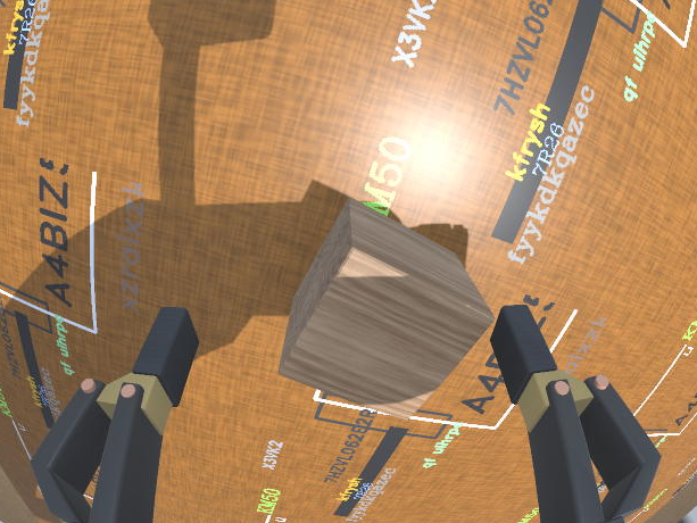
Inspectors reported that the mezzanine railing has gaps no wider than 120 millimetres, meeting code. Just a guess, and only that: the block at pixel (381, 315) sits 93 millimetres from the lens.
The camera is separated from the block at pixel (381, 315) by 125 millimetres.
